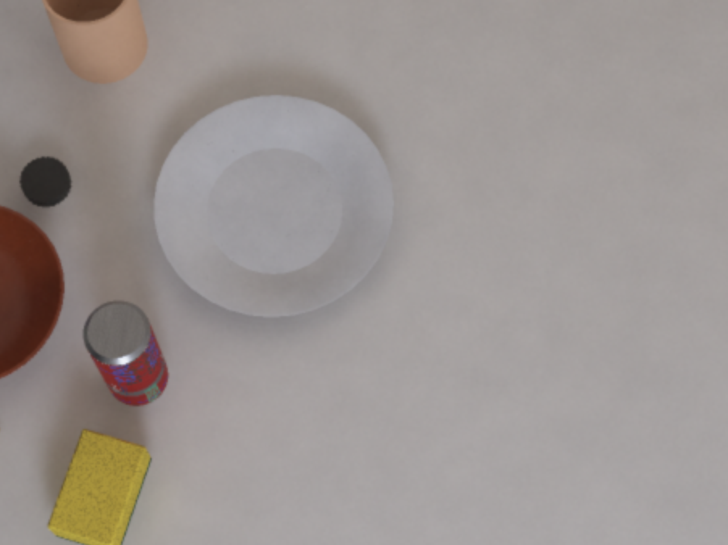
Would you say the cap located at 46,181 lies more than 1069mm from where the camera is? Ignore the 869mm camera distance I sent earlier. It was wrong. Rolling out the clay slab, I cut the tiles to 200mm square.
Yes
